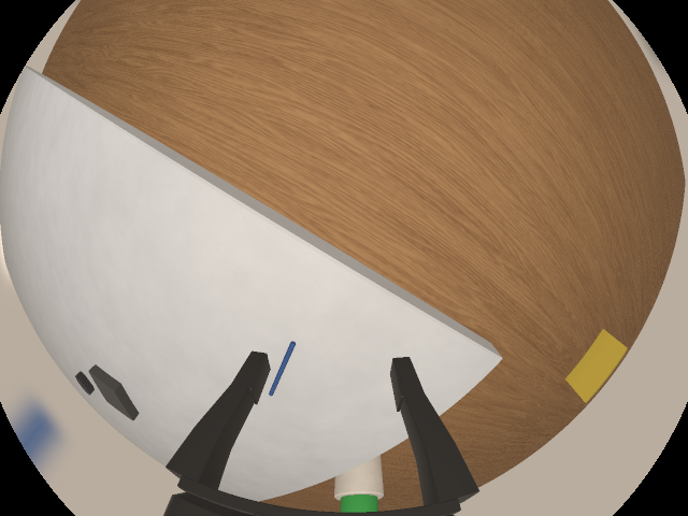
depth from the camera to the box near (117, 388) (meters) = 0.204
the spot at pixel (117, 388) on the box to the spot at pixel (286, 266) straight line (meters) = 0.398
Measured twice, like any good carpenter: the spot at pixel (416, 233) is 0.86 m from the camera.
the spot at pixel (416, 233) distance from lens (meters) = 0.86
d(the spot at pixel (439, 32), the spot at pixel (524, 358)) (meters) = 1.827
